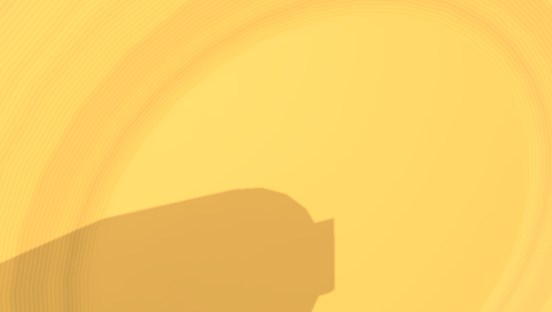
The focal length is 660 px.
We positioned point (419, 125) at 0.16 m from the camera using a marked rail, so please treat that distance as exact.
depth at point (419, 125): 0.16 m
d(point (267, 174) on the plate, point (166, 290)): 0.035 m
